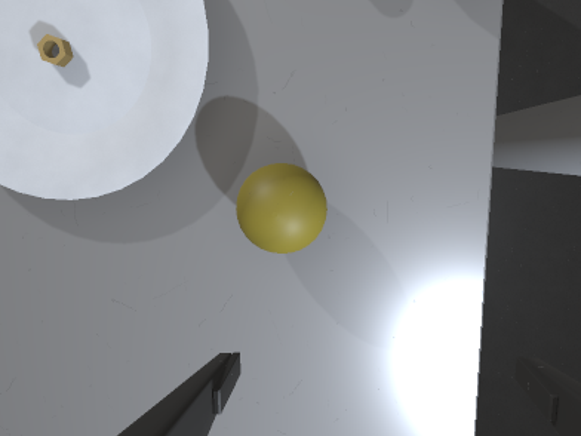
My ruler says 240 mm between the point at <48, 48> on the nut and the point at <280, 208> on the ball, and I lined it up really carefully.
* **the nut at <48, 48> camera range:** 391 mm
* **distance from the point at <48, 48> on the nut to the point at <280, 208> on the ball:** 240 mm
